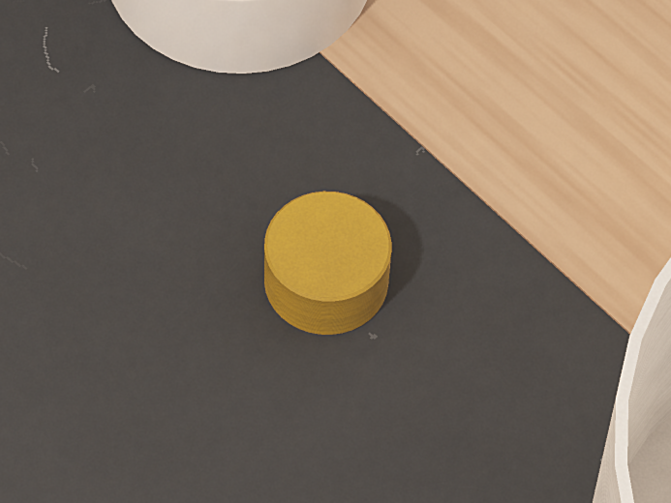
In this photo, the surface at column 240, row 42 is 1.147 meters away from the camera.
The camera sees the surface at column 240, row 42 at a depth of 1.147 meters.
